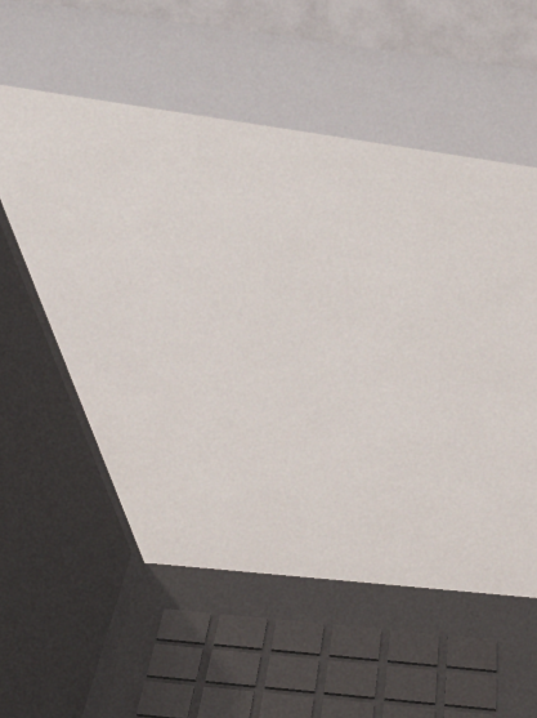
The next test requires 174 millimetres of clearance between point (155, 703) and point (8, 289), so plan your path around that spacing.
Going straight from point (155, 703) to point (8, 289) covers 137 millimetres.
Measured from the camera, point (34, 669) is 520 millimetres away.
